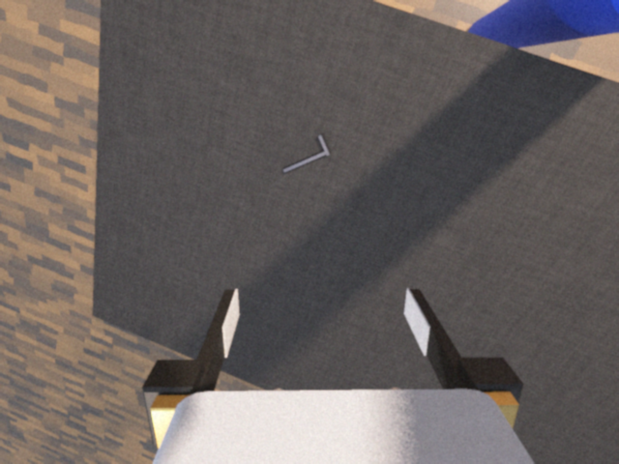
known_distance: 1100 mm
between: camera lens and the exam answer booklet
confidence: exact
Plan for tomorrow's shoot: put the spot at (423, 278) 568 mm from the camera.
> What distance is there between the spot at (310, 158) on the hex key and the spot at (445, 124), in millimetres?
~157 mm
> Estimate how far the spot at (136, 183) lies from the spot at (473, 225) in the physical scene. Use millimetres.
~461 mm
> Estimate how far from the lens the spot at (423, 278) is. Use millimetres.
~485 mm
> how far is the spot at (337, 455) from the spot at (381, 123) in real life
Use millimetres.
~386 mm
